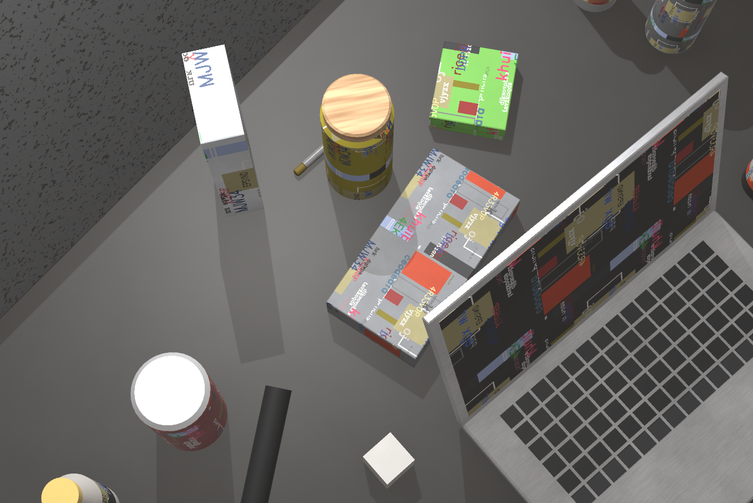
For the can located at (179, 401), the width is 2.5 inches.
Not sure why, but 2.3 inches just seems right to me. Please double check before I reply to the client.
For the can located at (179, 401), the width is 2.5 inches.
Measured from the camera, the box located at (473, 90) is 44.4 inches away.
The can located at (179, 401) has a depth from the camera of 36.7 inches.
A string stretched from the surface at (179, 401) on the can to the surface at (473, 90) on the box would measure 17 inches.
